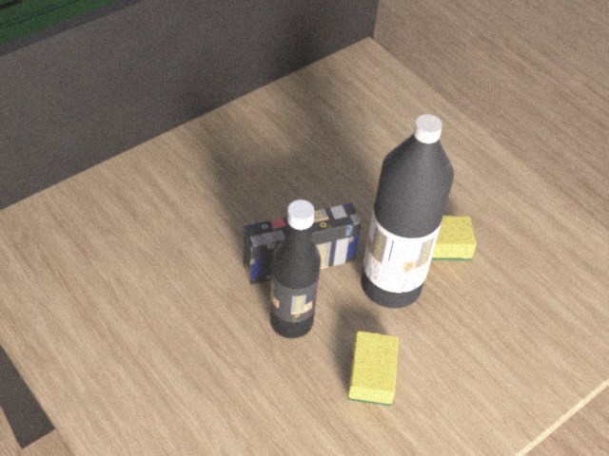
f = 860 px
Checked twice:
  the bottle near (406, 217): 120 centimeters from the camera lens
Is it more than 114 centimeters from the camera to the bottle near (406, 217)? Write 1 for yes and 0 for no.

1

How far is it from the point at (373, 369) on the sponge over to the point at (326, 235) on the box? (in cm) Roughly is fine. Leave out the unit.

22

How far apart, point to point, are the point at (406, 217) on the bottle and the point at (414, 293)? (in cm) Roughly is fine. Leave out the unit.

20

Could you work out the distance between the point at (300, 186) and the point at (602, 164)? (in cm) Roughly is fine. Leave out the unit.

151

